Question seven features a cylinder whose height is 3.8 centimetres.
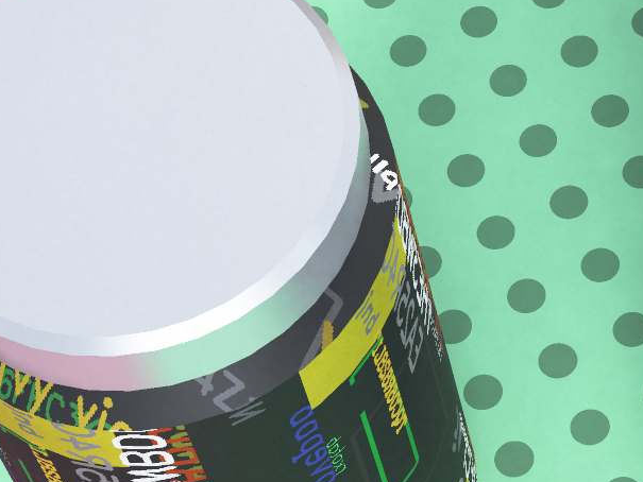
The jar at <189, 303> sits 46.7 centimetres from the camera.
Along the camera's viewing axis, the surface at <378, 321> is 49.5 centimetres out.
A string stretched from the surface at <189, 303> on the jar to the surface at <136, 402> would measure 2.1 centimetres.
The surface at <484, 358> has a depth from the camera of 60.4 centimetres.
